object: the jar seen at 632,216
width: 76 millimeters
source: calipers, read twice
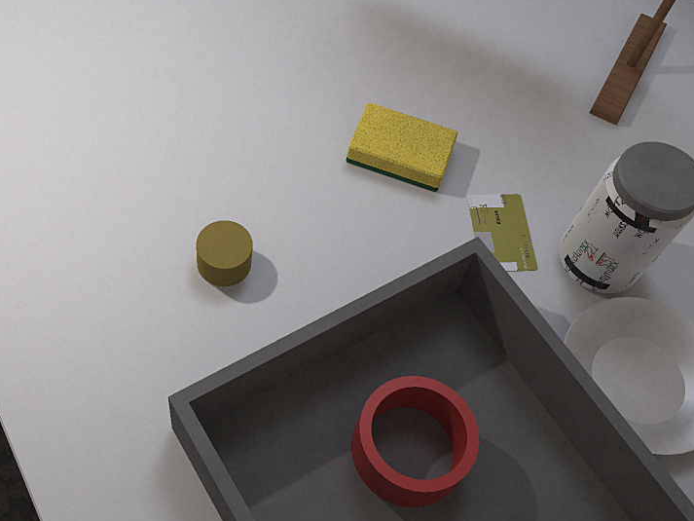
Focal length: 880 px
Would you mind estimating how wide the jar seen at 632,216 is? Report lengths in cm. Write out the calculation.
Actual size ≈ 7.6 cm, as given
So the width is 7.6 cm.
